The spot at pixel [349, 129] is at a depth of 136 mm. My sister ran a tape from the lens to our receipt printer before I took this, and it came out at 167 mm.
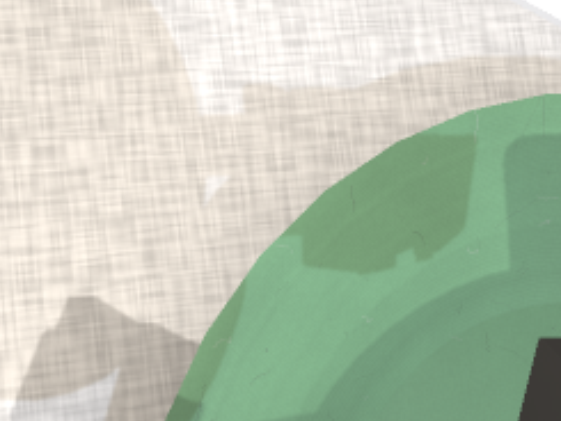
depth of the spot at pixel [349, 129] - 136 mm
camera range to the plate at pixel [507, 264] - 133 mm
